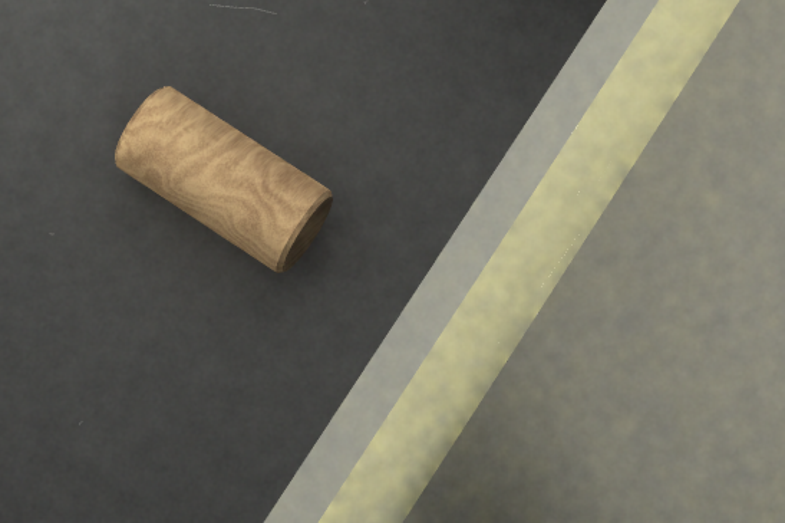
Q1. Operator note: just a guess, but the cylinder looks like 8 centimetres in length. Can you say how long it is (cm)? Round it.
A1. 6 centimetres

